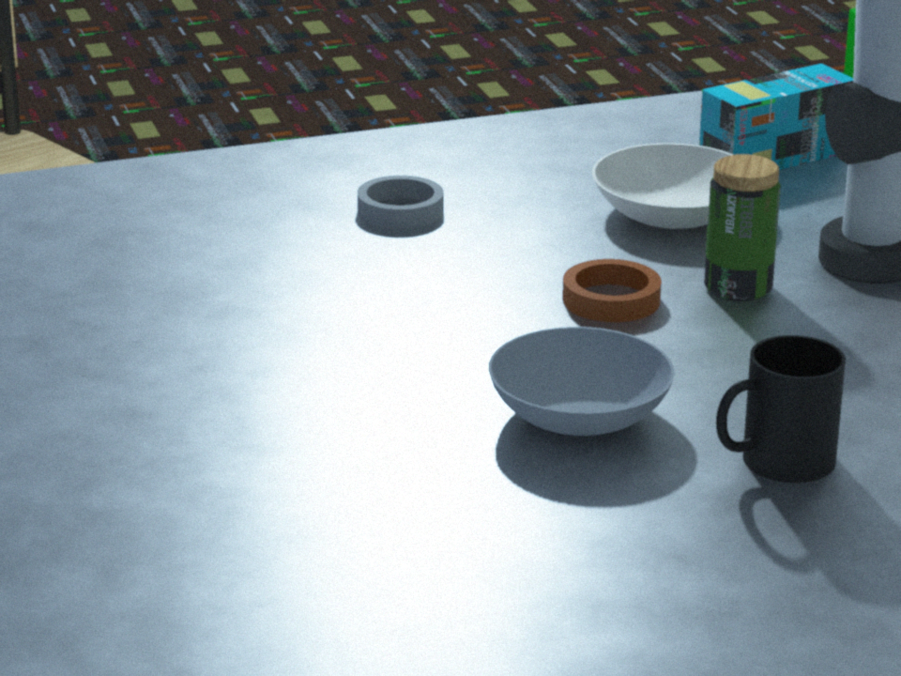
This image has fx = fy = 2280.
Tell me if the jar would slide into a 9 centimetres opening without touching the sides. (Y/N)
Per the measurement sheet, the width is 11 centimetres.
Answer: N.
